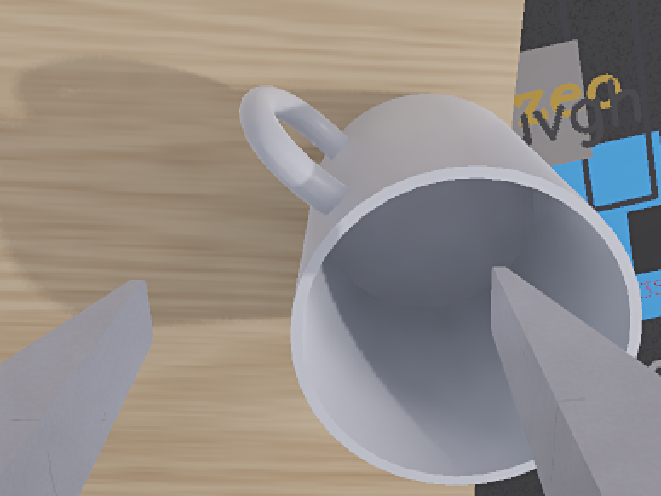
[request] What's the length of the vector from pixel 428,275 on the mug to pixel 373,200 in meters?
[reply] 0.128 metres
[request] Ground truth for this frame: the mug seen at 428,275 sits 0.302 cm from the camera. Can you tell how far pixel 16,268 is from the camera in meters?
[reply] 0.31 metres
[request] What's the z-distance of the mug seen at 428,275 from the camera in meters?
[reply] That 0.302 cm doesn't fit this picture. I'd estimate 0.302 metres.
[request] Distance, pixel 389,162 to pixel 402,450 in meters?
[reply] 0.082 metres
